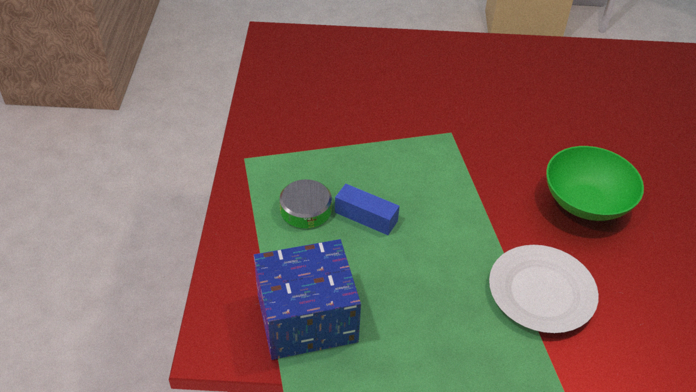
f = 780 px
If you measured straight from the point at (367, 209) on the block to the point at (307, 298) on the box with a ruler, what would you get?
About 24.1 cm
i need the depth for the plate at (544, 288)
About 119.4 cm
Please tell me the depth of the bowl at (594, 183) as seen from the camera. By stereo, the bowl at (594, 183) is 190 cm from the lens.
190 cm
